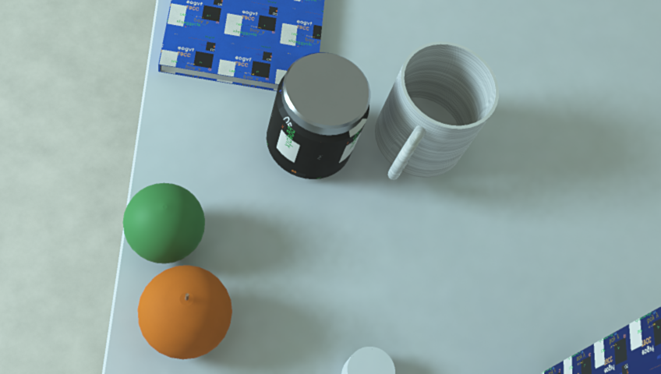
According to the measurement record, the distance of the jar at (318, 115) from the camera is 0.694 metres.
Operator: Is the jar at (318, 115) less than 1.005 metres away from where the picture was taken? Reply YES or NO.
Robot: YES
